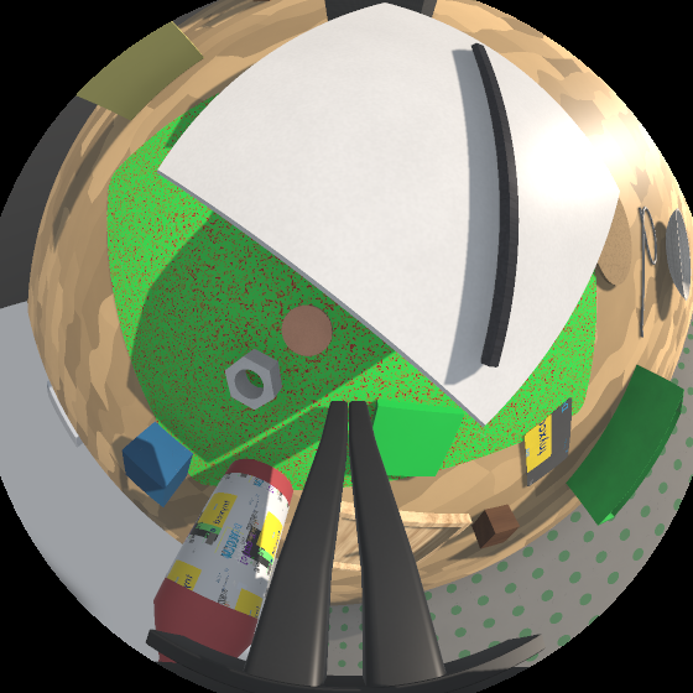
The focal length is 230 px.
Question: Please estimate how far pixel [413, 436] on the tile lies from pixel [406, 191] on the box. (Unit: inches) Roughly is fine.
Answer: 5

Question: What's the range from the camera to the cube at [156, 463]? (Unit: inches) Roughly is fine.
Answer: 4

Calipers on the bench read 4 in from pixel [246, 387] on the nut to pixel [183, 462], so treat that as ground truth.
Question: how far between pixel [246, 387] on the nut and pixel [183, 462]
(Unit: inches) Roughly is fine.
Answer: 4

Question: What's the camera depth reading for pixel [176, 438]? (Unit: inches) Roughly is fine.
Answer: 6

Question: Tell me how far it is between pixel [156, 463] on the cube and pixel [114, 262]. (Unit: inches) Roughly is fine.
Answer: 6

